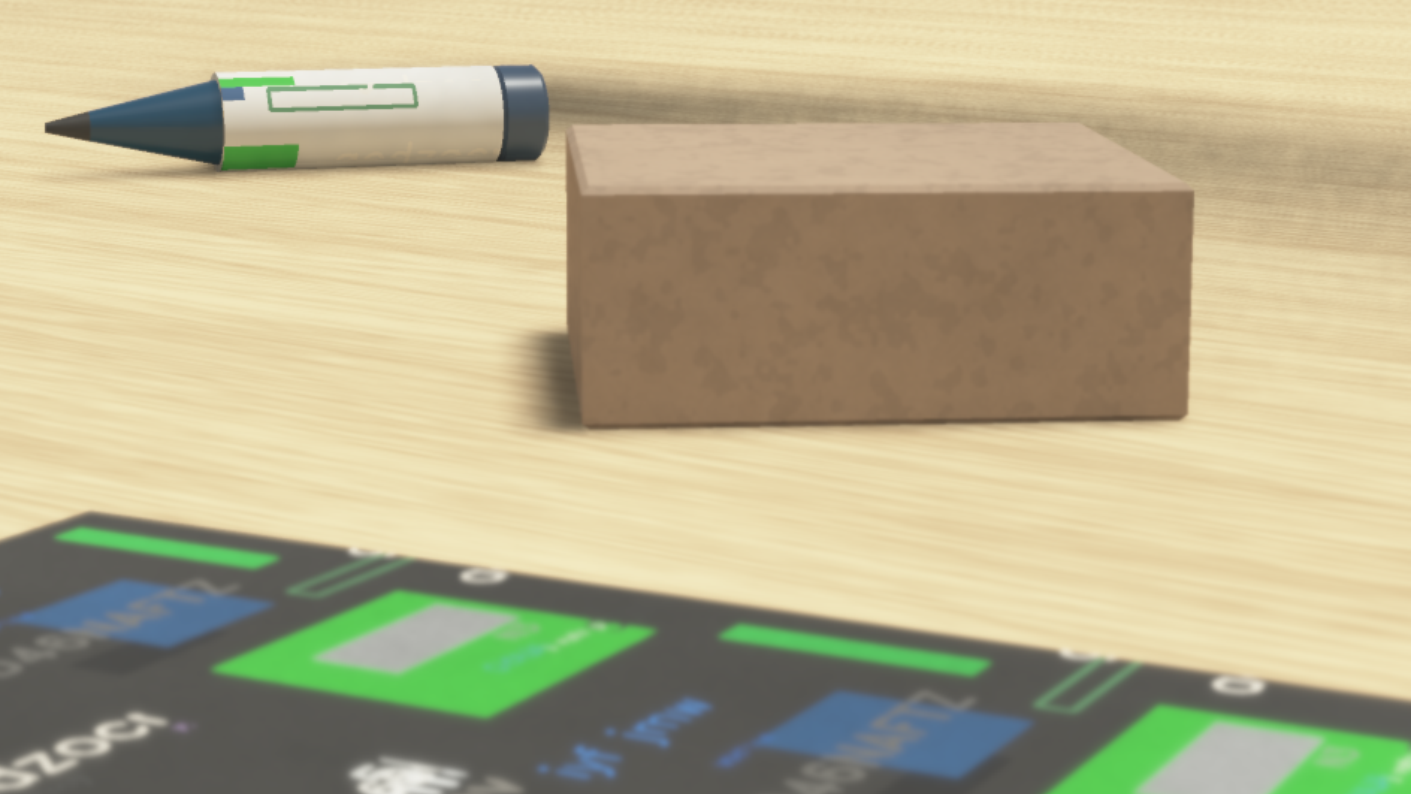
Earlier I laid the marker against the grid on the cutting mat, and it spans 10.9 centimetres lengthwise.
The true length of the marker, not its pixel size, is 10.9 centimetres.
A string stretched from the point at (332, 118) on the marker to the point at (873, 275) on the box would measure 28 centimetres.
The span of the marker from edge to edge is 2.1 centimetres.
